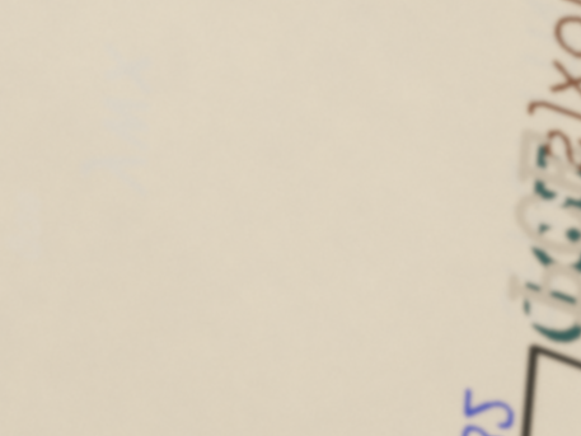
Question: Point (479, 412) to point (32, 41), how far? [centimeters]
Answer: approx. 4.2 cm

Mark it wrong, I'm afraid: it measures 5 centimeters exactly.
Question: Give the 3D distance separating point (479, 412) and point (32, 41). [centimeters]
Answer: 5 cm

